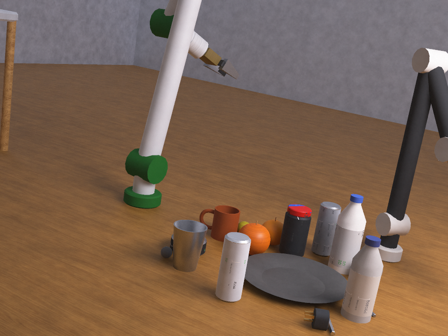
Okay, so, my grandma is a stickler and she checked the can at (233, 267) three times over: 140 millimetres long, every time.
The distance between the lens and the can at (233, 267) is 1144 millimetres.
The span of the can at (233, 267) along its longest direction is 140 millimetres.
